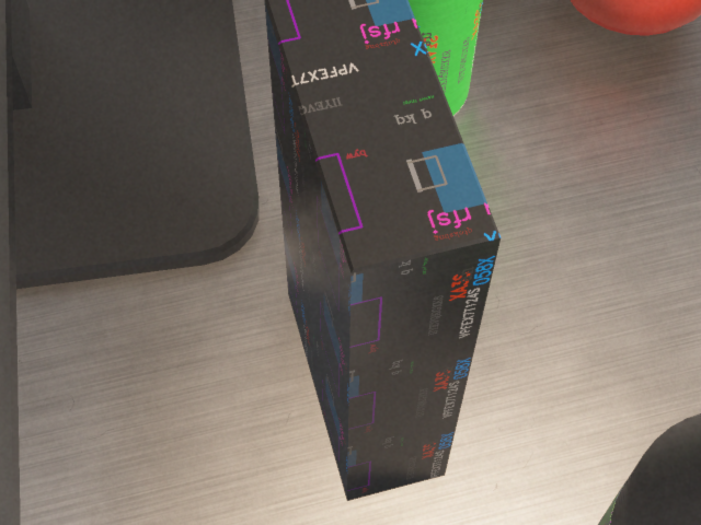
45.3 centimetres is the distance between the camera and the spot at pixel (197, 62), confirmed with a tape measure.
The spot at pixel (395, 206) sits 25.3 centimetres from the camera.
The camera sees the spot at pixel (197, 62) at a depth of 45.3 centimetres.
